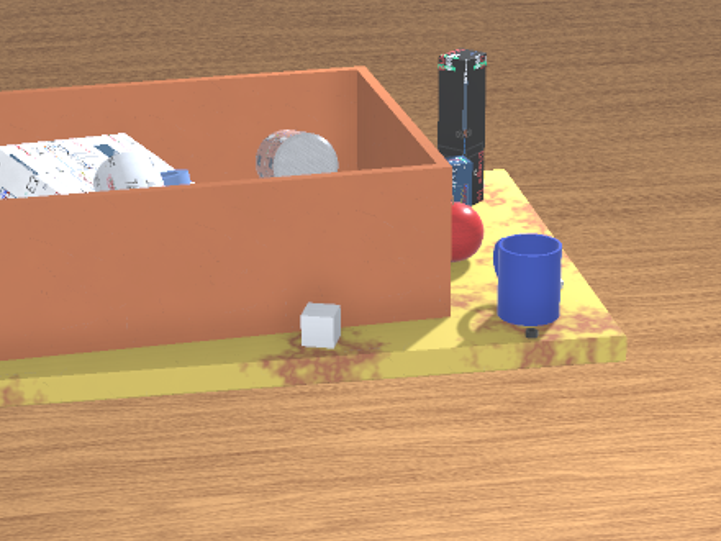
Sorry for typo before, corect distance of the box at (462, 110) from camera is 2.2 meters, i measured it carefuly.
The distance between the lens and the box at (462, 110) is 2.2 meters.
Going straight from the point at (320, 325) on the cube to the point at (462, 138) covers 0.4 meters.
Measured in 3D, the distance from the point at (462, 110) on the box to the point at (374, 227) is 0.4 meters.
